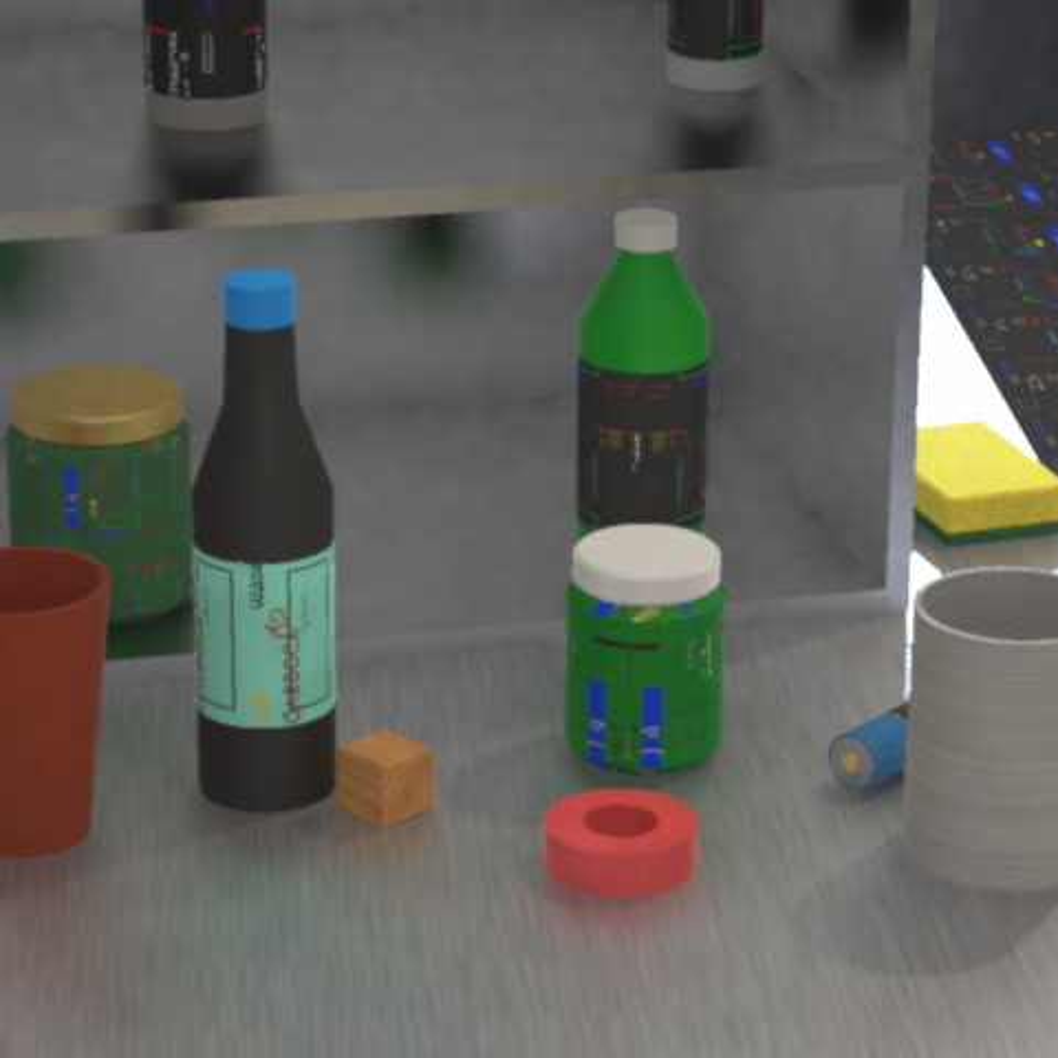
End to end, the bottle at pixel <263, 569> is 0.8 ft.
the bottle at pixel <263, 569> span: 0.8 ft.
